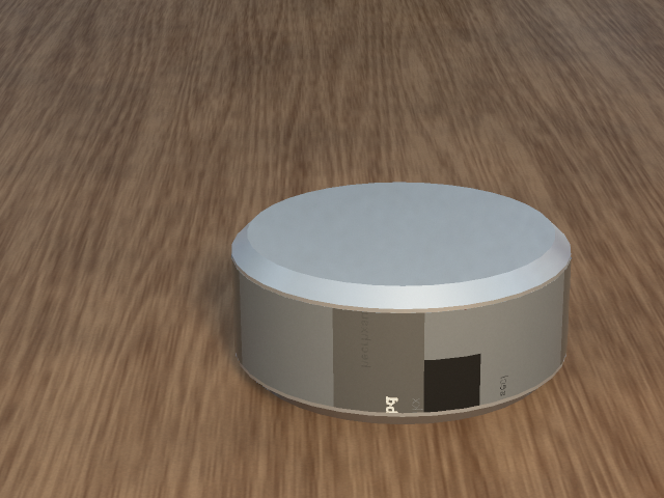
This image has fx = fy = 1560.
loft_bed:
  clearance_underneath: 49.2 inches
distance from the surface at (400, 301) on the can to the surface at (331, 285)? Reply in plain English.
Looks like 0.7 inches.
